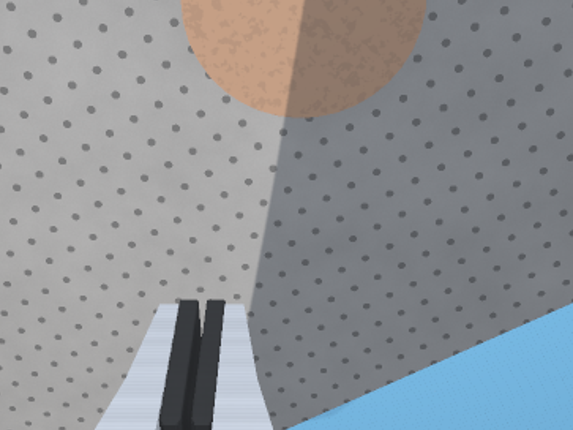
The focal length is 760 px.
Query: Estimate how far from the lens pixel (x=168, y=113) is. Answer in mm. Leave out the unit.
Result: 347
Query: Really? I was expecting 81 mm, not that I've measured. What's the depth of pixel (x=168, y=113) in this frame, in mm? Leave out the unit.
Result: 347
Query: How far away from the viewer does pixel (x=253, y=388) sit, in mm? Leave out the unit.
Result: 78
